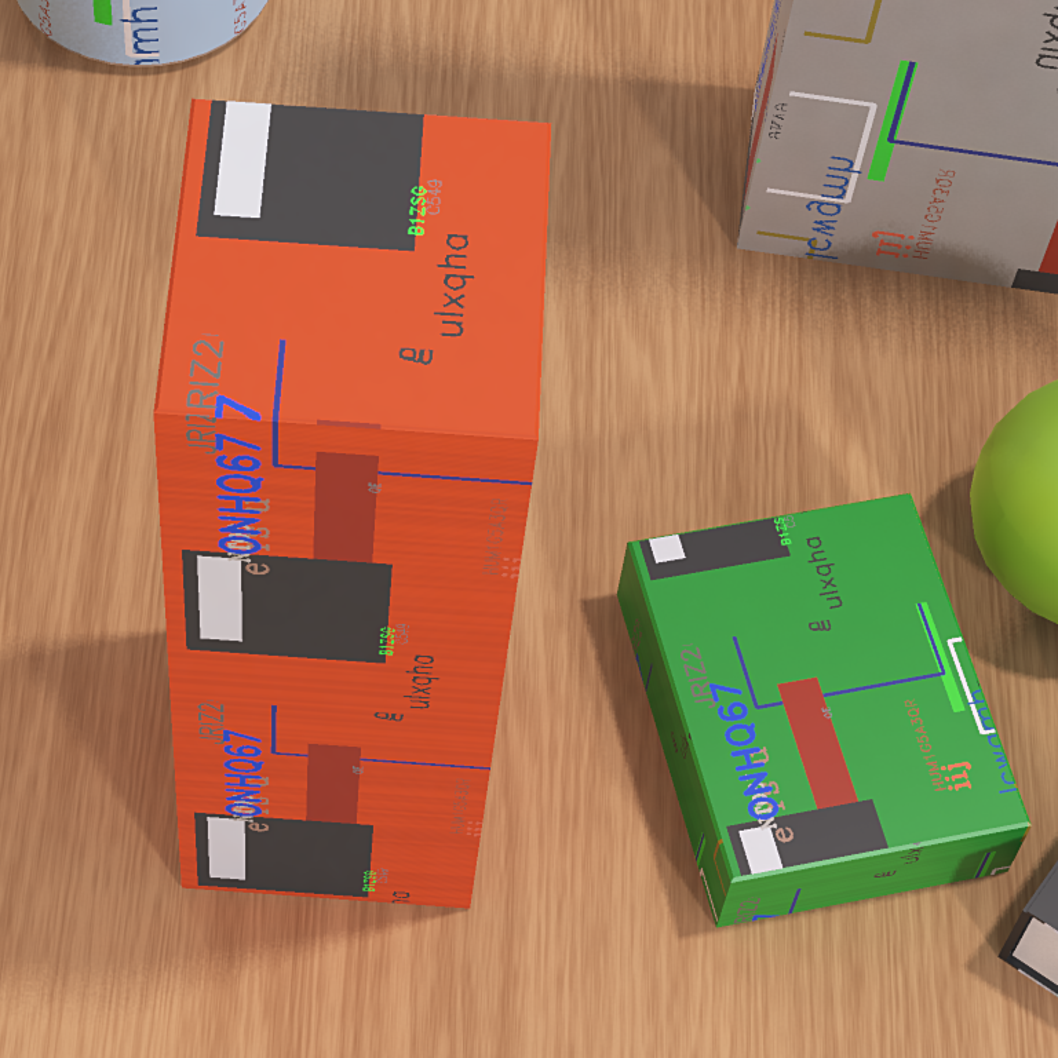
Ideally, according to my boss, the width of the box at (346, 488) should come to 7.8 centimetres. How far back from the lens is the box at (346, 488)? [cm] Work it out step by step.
Physical span ≈ 6.6 cm
Endpoints: (159, 491), (527, 517)
Span in pixels = √((527 − 159)² + (517 − 491)²) = 369 px
Focal length ≈ 2960 px
Depth = focal length × physical span / span in pixels = 2960 × 6.6 / 369 = 52.9 cm
